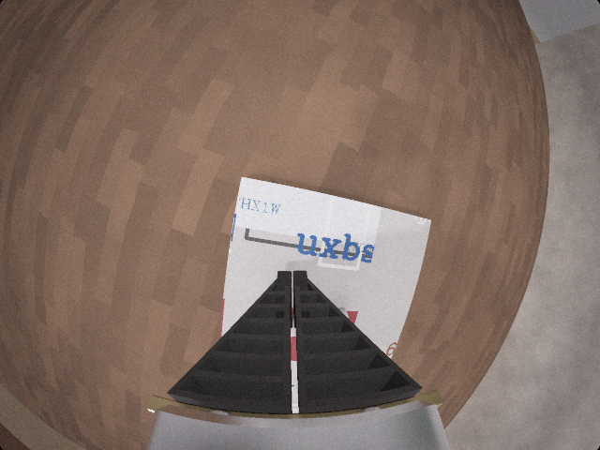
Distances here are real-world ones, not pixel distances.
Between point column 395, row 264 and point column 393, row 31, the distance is 6.9 in.
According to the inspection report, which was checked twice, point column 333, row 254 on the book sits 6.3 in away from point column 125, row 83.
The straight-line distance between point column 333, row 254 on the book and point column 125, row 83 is 6.3 in.
